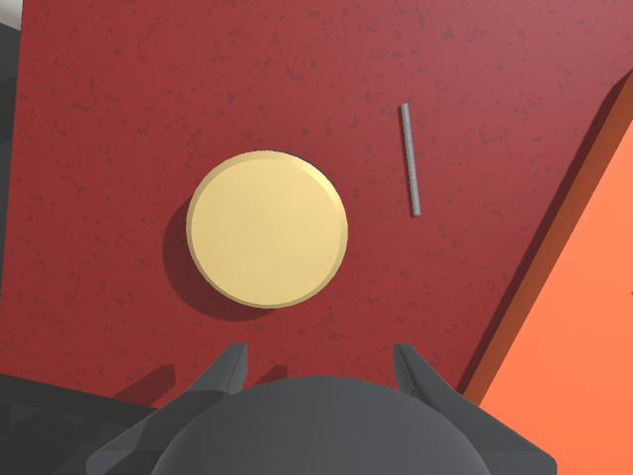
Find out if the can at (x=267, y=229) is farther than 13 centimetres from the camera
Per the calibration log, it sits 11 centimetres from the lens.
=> No
